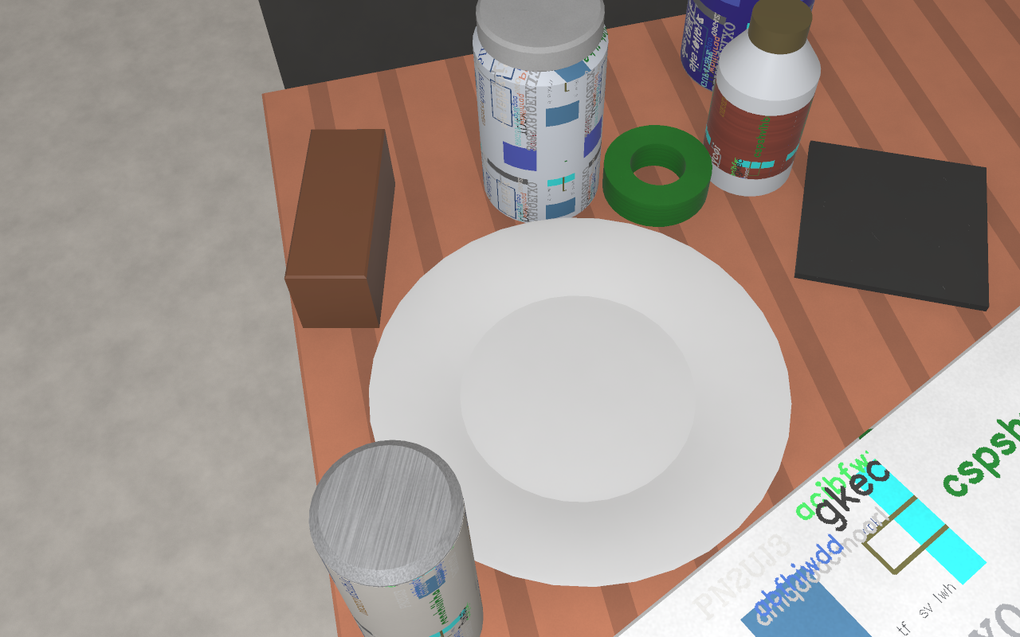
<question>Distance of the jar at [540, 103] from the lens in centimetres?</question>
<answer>roughly 48 cm</answer>
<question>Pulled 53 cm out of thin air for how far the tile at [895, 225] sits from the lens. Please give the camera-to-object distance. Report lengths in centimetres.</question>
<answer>roughly 55 cm</answer>
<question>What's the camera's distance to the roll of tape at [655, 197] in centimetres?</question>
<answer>roughly 55 cm</answer>
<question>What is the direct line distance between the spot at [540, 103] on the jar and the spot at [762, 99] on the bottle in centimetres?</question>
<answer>roughly 12 cm</answer>
